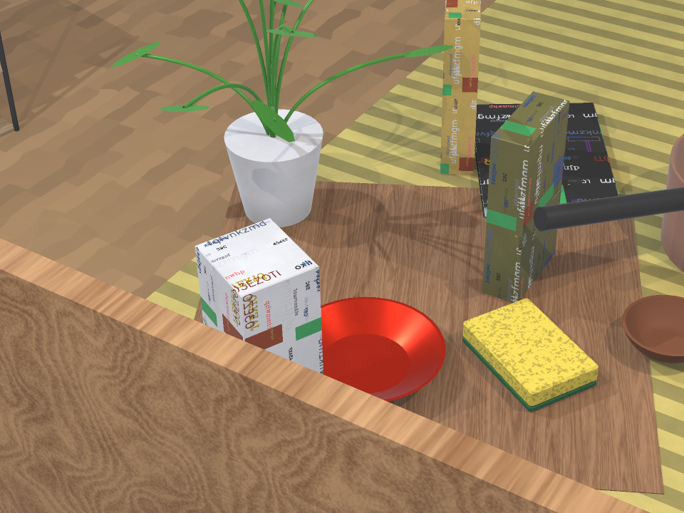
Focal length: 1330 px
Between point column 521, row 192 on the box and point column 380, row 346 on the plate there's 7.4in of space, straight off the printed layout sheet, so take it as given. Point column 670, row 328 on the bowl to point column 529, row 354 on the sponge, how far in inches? 5.8
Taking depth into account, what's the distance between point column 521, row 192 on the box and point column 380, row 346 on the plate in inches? 7.4
